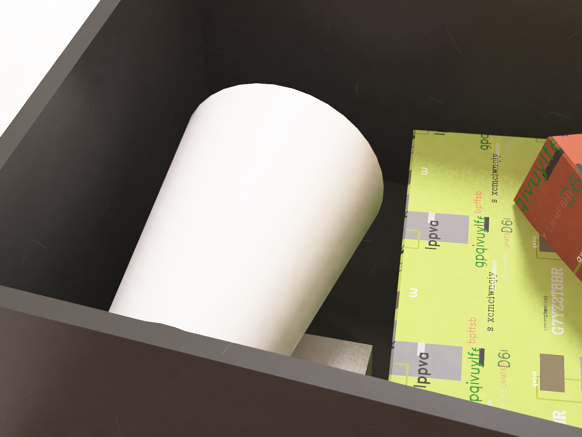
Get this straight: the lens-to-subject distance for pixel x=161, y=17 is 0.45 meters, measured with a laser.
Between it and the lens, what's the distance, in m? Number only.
0.45
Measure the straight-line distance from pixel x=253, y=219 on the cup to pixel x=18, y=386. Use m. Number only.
0.086
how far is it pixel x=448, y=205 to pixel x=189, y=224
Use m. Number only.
0.085
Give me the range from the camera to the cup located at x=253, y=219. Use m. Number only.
0.383
